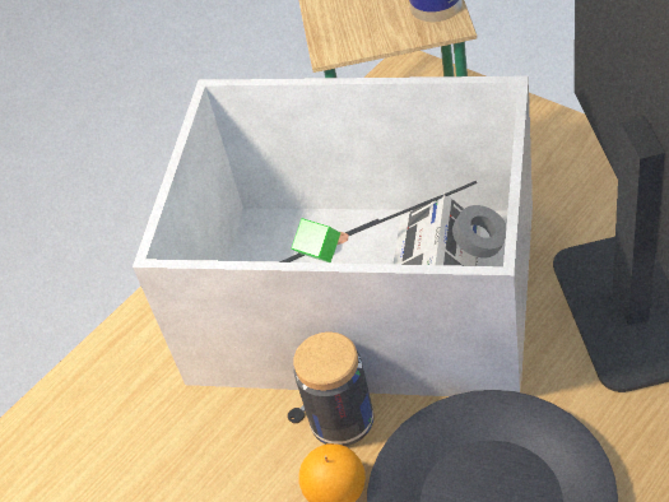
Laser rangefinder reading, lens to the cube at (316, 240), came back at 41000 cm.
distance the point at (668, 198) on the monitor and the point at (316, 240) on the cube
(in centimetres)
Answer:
They're about 38.4 cm apart.
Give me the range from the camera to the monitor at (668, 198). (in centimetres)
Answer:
Close to 113.1 cm.
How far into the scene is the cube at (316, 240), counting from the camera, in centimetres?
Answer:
About 126.8 cm, going by the photo. Is 41000 cm a typo?
